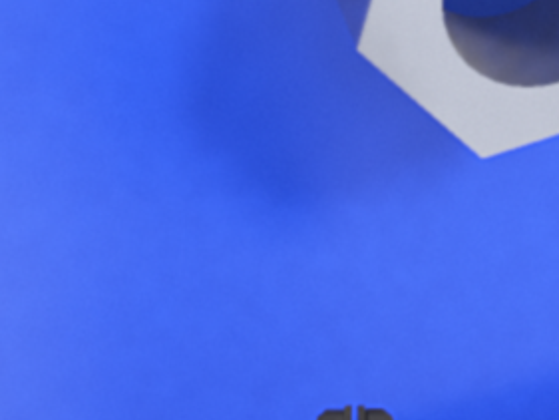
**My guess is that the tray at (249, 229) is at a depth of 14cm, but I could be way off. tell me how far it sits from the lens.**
14.5cm.

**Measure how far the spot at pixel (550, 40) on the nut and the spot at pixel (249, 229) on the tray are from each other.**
5.1cm.

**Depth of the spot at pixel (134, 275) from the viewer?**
14.7cm.

